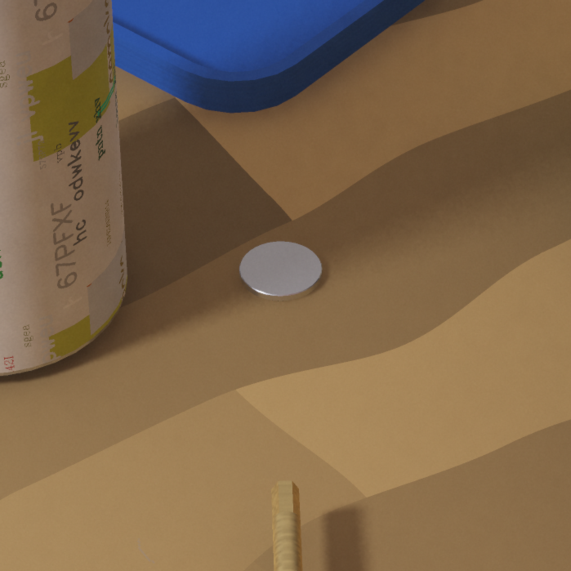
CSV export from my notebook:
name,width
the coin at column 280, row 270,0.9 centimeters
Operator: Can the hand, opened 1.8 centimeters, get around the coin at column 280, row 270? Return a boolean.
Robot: True
